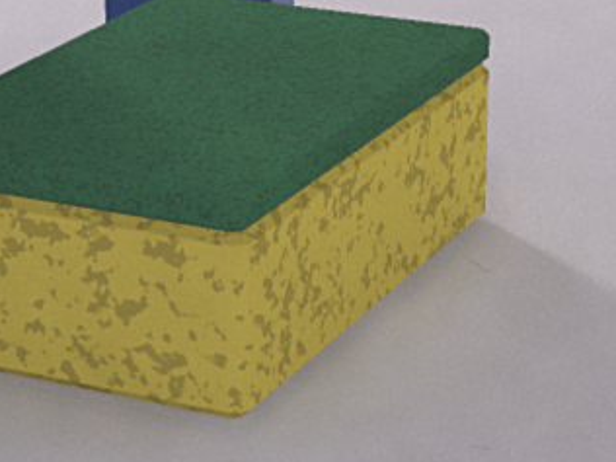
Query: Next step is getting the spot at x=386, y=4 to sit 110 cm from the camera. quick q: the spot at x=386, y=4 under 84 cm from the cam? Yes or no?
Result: Yes.
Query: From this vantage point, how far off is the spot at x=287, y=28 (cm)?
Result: ~47.1 cm.
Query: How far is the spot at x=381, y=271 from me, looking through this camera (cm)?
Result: ~43.5 cm.
